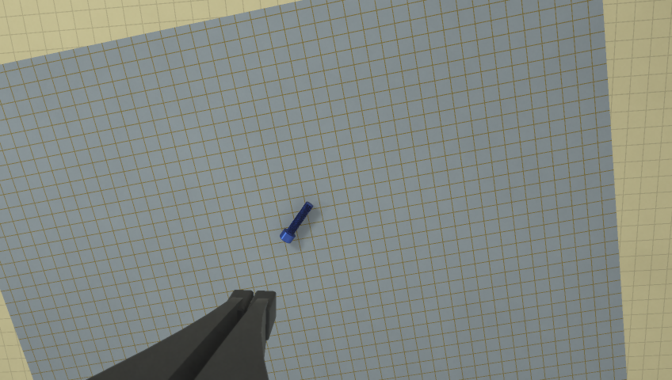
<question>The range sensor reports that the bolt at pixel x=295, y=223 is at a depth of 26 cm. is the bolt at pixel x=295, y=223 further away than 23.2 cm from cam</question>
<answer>yes</answer>
